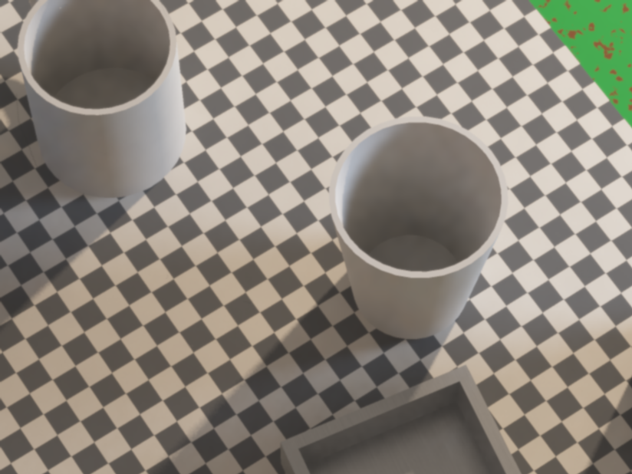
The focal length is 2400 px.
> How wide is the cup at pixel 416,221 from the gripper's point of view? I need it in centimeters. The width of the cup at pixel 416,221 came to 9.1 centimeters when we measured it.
9.1 centimeters wide.
